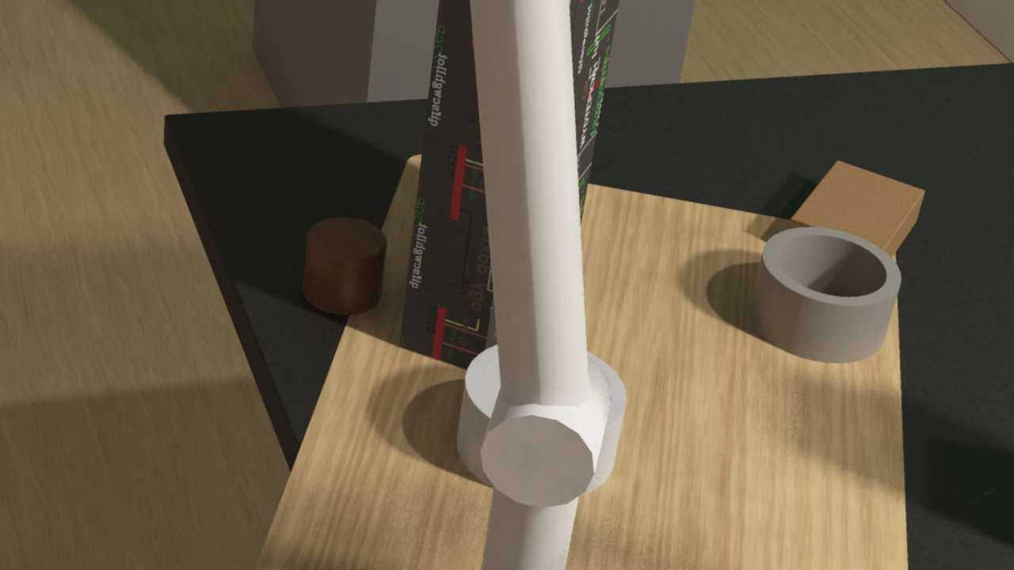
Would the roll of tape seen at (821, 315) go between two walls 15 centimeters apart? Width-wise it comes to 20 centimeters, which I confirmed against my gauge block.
no
